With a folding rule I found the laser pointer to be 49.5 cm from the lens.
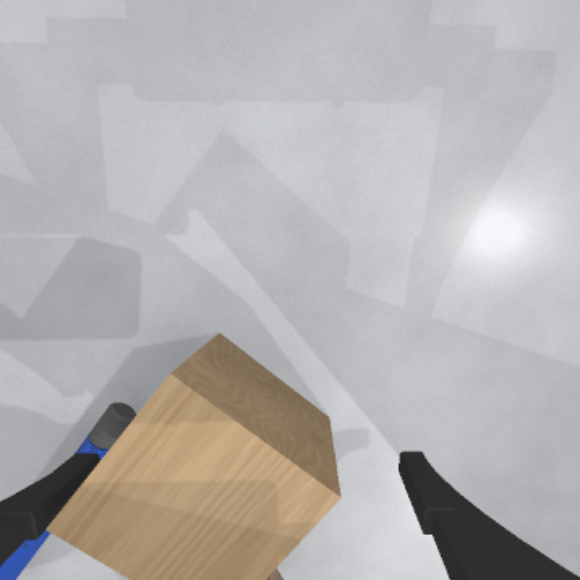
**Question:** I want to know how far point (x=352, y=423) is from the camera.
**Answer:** roughly 14 cm

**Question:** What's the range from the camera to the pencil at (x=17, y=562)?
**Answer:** roughly 14 cm

